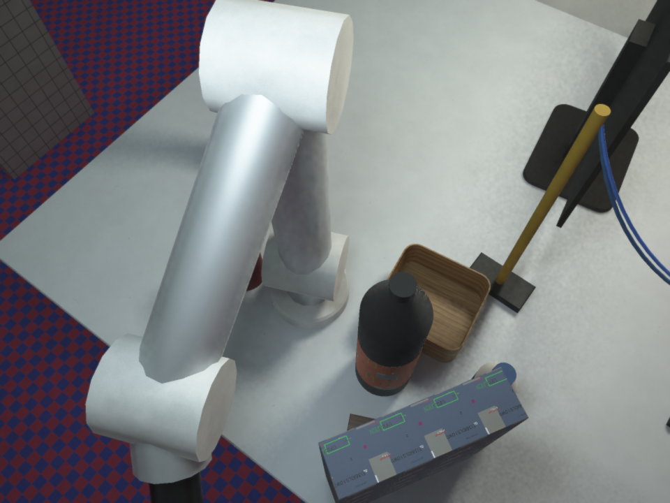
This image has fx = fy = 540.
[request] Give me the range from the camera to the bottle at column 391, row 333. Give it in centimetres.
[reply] 61.1
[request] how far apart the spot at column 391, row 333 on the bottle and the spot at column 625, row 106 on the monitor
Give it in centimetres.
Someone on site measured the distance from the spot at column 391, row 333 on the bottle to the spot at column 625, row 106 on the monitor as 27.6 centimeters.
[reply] 27.6
